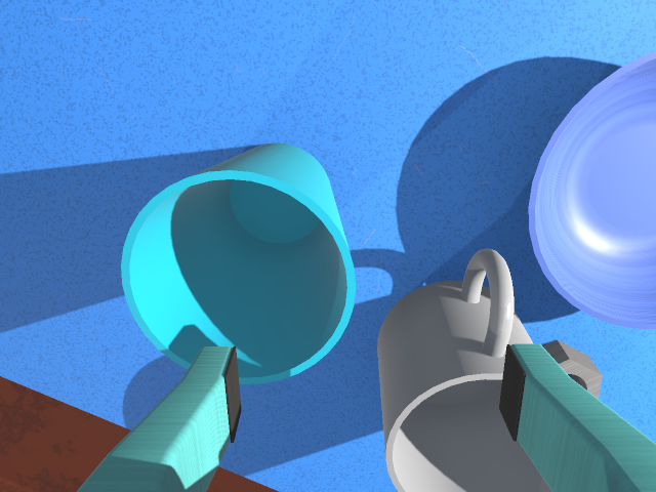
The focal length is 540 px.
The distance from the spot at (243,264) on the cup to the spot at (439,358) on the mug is 0.105 metres.
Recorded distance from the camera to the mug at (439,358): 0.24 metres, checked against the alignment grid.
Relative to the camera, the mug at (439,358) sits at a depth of 0.24 metres.
